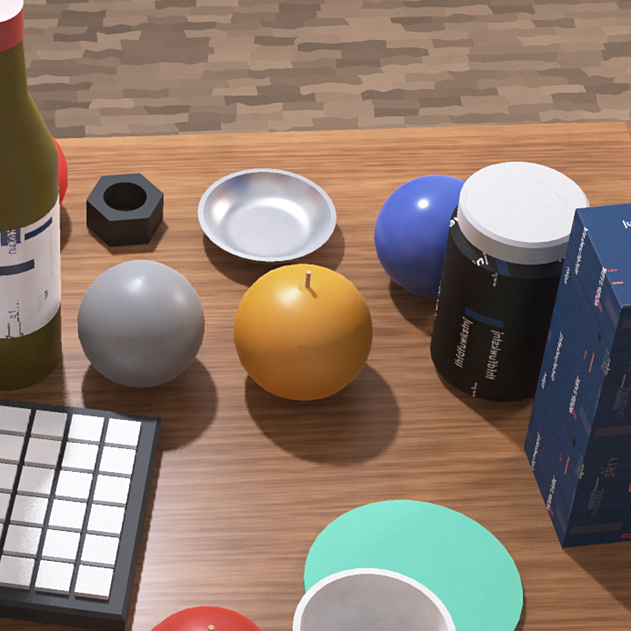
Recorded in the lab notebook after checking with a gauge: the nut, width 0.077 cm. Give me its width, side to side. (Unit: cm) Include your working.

0.077 cm can't be right, so I'll go by the picture.
Distance from the camera ≈ 116.1 cm
Edge pixels: (86, 212), (162, 207)
Span in the image = √((162 − 86)² + (212 − 207)²) = 76 px
Focal length ≈ 2050 px
Actual span = distance from the camera × span in the image ÷ focal length = 116.1 × 76 ÷ 2050 = 4.3 cm
